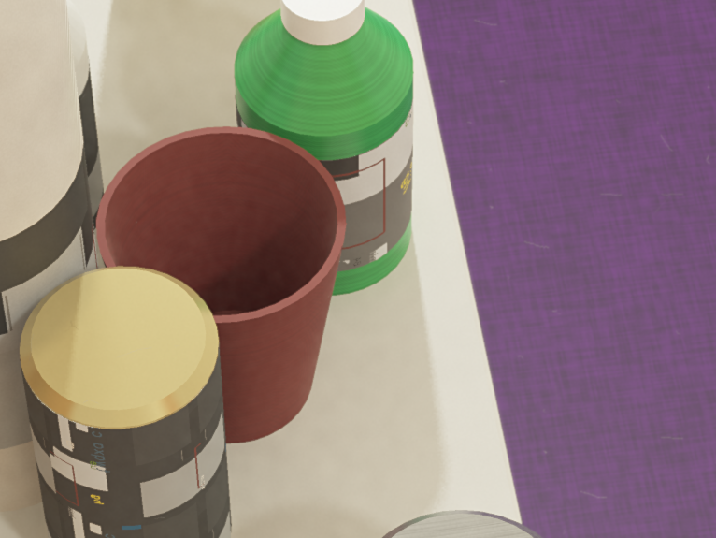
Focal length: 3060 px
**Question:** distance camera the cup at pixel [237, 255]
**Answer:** 114.7 cm

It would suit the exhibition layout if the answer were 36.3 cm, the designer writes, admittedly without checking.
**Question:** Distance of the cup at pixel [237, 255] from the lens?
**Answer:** 114.7 cm

